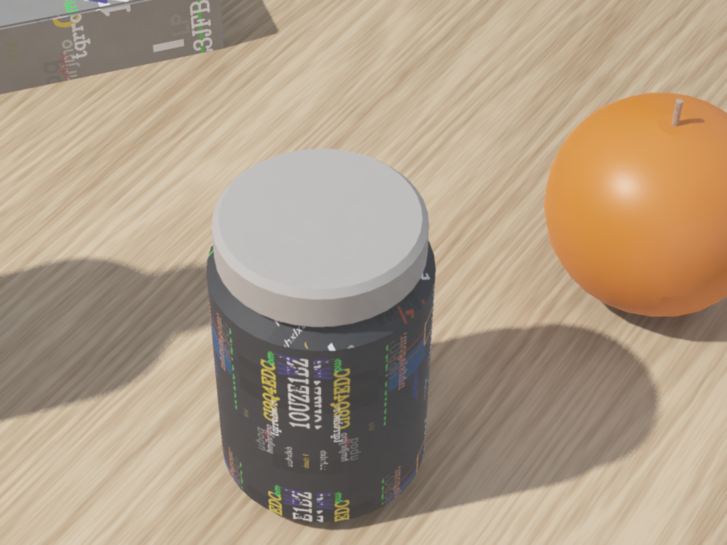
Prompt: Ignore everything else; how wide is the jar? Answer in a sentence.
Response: I'd say 2.6 inches.

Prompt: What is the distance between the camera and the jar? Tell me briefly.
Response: Roughly 16.7 inches.

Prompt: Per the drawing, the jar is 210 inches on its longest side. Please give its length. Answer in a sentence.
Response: Roughly 4.7 inches. The 210 inches figure must have the wrong number or unit.

